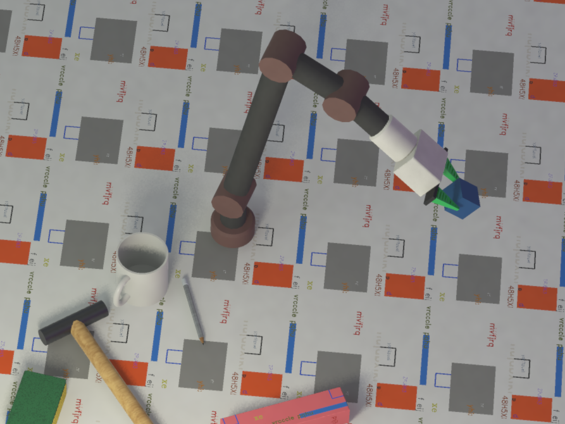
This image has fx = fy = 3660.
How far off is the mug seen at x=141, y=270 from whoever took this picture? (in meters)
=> 5.71m
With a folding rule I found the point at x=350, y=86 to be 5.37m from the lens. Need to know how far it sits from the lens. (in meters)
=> 5.37m
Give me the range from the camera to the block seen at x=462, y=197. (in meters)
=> 5.44m
